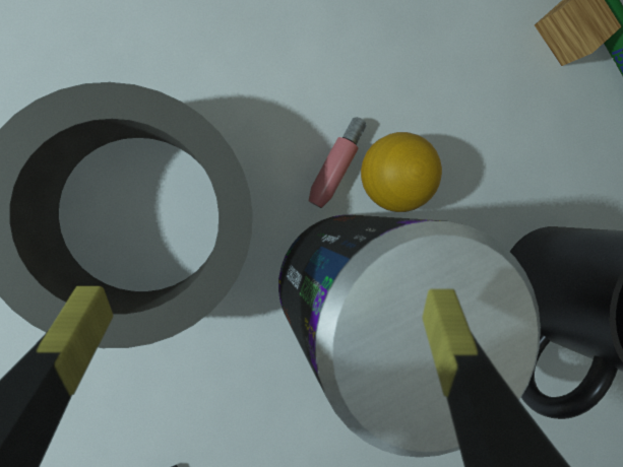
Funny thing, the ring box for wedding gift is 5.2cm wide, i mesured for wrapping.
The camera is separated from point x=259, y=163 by 22.6cm.
